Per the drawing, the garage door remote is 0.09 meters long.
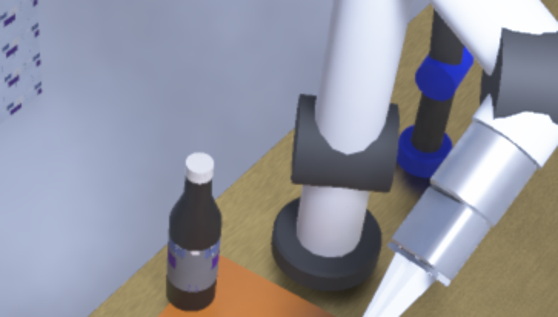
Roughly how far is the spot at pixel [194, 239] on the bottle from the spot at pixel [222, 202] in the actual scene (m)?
0.23 meters
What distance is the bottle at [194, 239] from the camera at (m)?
1.6 meters
